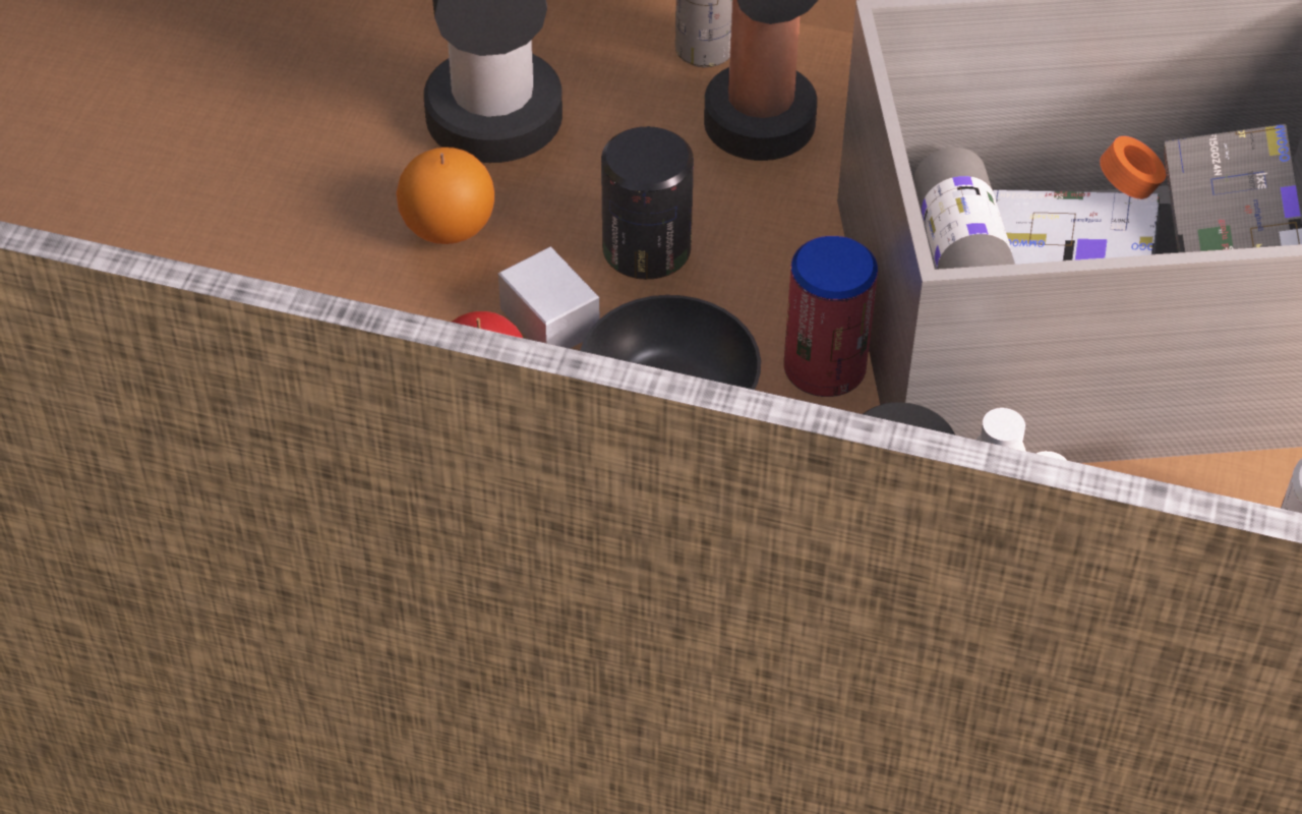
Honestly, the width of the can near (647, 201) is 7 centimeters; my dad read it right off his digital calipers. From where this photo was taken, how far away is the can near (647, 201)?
Approx. 180 centimeters.
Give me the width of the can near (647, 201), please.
7 centimeters.
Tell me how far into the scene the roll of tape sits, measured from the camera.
Approx. 181 centimeters.
